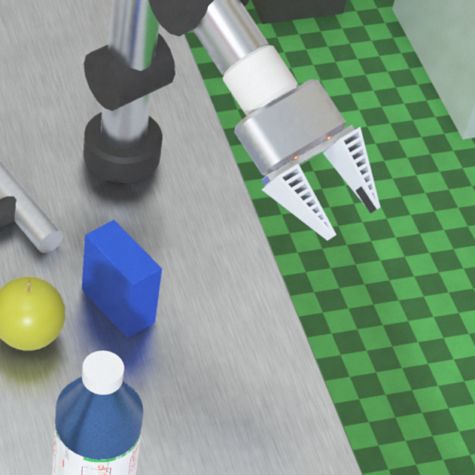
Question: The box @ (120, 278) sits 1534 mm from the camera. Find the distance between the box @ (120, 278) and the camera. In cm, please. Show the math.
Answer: Depth = 153.4 cm (your figure)
No estimate is needed, so the answer is 153.4 cm.
